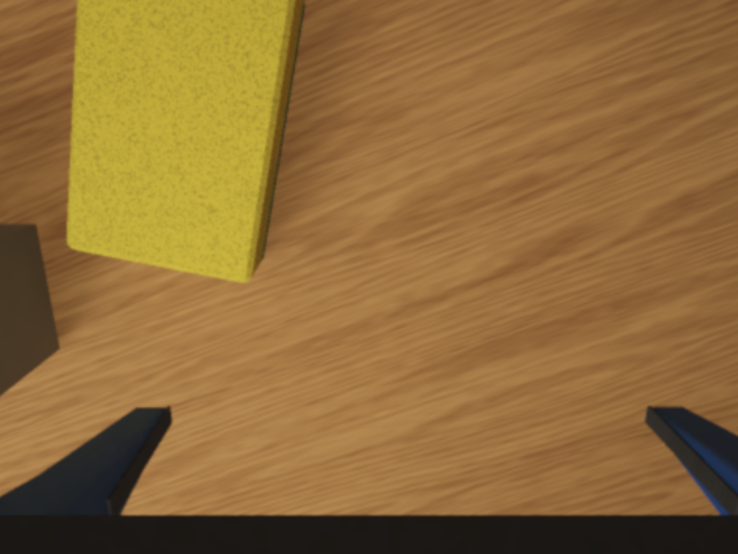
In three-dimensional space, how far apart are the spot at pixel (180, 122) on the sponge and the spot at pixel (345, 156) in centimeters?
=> The straight-line distance between the spot at pixel (180, 122) on the sponge and the spot at pixel (345, 156) is 6.7 centimeters.
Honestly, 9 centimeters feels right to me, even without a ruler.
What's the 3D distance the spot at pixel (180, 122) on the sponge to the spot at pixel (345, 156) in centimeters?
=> As the crow flies, the spot at pixel (180, 122) on the sponge to the spot at pixel (345, 156) is 6.7 centimeters.
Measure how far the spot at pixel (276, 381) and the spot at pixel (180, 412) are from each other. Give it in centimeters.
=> The straight-line distance between the spot at pixel (276, 381) and the spot at pixel (180, 412) is 5.1 centimeters.
